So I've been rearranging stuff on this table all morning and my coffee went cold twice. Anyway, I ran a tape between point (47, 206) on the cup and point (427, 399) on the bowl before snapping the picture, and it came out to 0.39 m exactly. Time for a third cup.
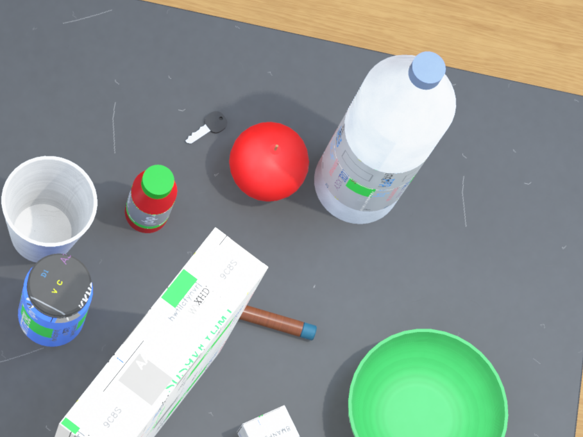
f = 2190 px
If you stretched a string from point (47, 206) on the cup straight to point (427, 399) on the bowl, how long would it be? 0.39 m
